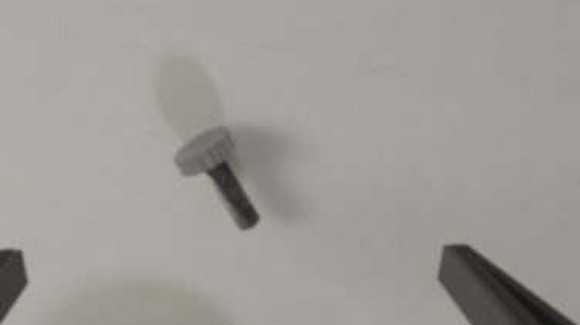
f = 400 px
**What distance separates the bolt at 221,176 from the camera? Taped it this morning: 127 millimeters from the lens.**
127 millimeters

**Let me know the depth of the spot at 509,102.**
148 millimeters

